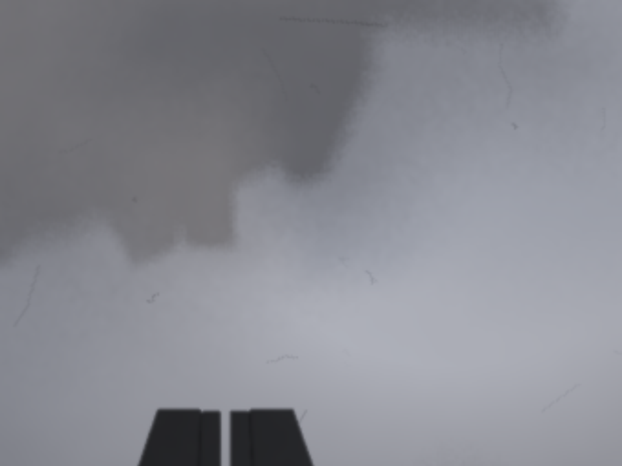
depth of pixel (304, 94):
16.1 centimetres
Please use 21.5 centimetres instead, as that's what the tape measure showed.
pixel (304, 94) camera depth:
21.5 centimetres
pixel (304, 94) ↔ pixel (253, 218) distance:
2.9 centimetres
